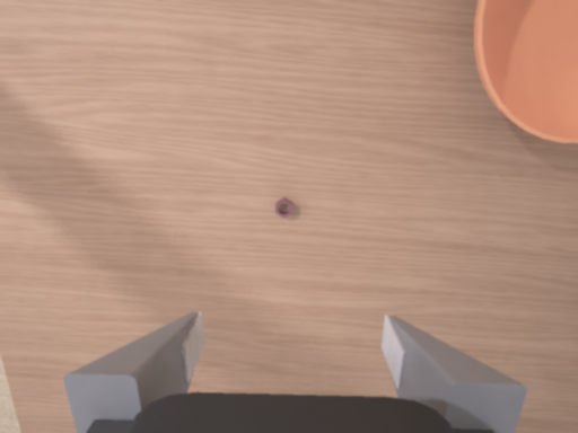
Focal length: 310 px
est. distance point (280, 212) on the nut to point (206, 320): 15.2 centimetres
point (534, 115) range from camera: 25 centimetres
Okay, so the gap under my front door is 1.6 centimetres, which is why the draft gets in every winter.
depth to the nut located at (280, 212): 29.3 centimetres
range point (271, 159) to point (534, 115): 22.1 centimetres
